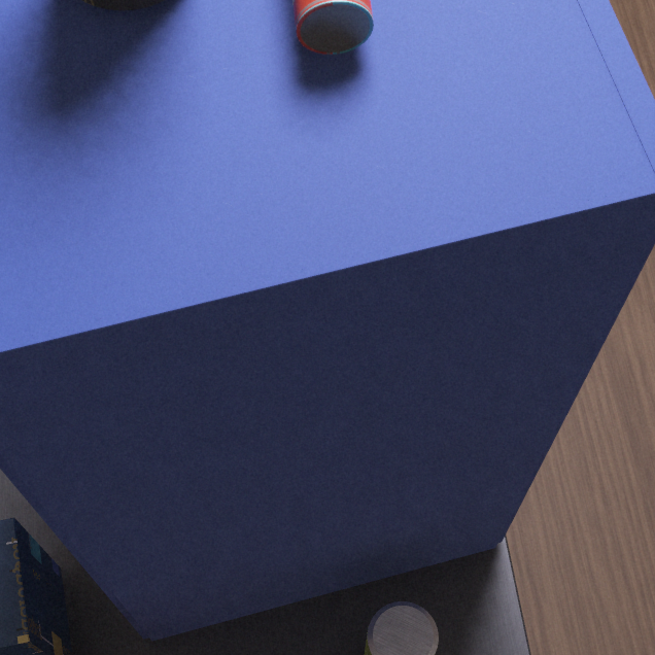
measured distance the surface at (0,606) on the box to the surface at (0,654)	38 mm
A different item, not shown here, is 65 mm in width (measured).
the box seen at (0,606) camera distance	826 mm
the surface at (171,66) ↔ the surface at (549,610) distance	1247 mm
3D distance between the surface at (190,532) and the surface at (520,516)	997 mm
